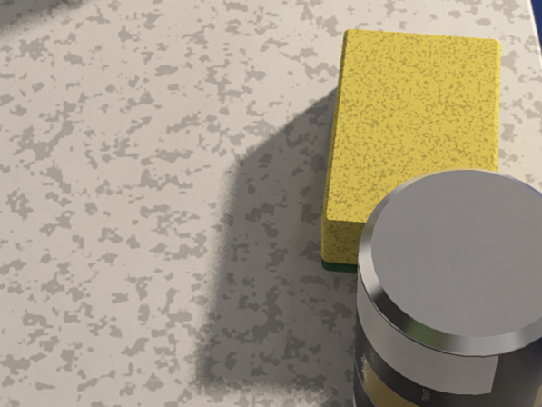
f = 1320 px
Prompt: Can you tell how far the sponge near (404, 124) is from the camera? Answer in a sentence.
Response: The sponge near (404, 124) sits 56 centimeters from the camera.

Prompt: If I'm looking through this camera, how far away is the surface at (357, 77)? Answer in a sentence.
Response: The camera is separated from the surface at (357, 77) by 57 centimeters.

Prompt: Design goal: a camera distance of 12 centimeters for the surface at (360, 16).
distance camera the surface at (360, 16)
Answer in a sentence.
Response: In camera coordinates, the surface at (360, 16) has a depth of 64 centimeters.

